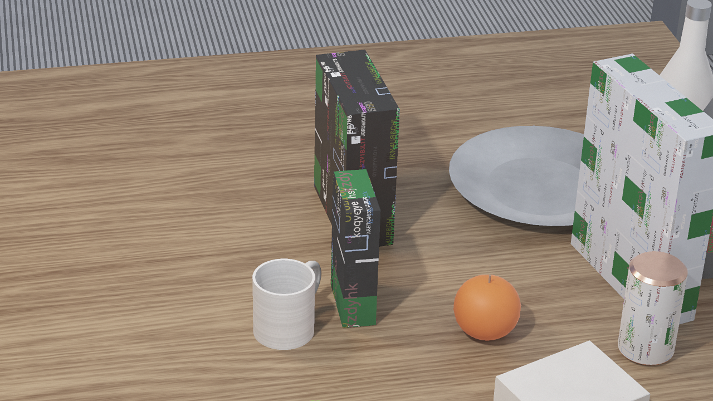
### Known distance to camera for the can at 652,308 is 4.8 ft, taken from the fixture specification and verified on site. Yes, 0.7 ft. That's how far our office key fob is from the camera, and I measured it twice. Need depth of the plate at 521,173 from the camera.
5.8 ft

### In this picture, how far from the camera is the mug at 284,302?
4.8 ft

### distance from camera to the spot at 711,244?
5.2 ft

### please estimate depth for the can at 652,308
4.8 ft

